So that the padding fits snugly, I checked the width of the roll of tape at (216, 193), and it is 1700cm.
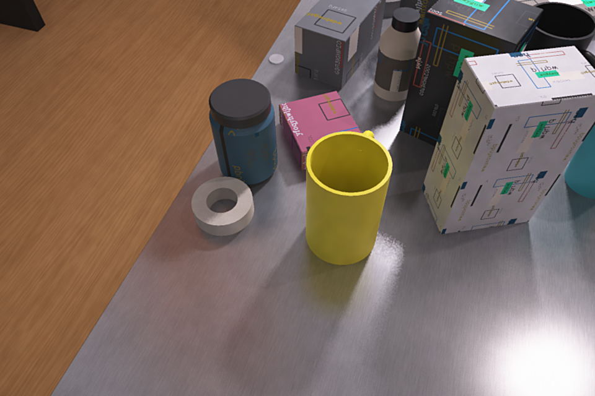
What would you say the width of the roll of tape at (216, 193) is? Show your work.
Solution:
1700cm can't be right, so I'll go by the picture.
Distance from the camera ≈ 47.1 cm
Endpoints: (194, 215), (252, 197)
Size in pixels = sqrt((252 - 194)^2 + (215 - 197)^2) = 61 px
Focal length ≈ 470 px
Physical size = distance from the camera * size in pixels / focal length = 47.1 * 61 / 470 = 6.1 cm
